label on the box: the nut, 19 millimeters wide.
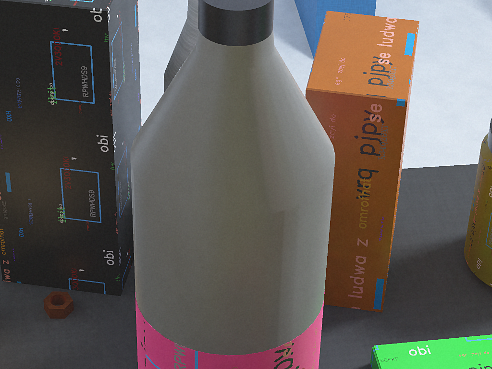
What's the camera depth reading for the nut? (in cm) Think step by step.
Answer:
True size = 1.9 cm (as stated)
Endpoints: (43, 305), (73, 305)
Size in the image = 73 - 43 = 30 px
Focal length ≈ 1300 px
Depth = focal length * true size / size in the image = 1300 * 1.9 / 30 = 82.3 cm
